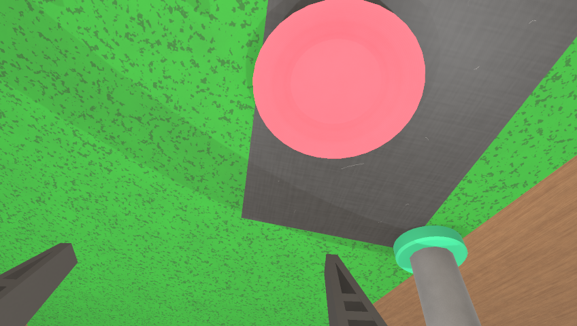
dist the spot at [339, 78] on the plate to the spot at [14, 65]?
318 millimetres
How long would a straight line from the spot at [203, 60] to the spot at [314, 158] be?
151 millimetres
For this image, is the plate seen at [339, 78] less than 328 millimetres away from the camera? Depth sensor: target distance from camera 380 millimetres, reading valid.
no
